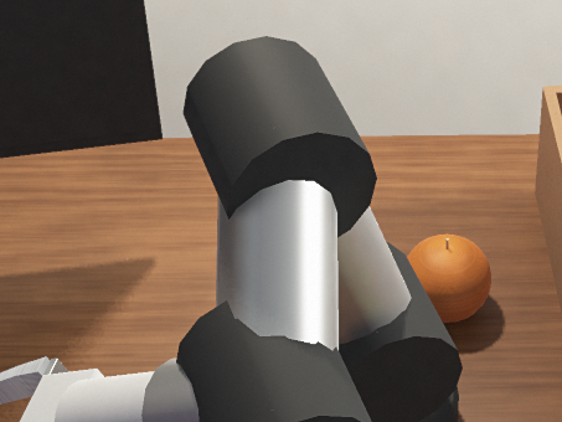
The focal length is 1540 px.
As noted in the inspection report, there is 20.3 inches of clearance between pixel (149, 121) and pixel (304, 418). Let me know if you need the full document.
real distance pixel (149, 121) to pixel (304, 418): 20.3 inches
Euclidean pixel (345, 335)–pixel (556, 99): 14.4 inches
